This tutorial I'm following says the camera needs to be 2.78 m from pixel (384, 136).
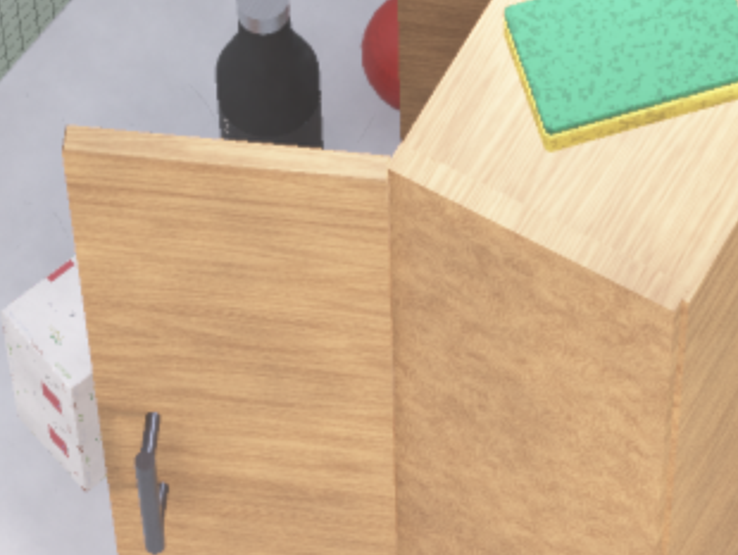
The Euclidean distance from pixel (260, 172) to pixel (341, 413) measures 0.27 m.
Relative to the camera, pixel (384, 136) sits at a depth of 3.46 m.
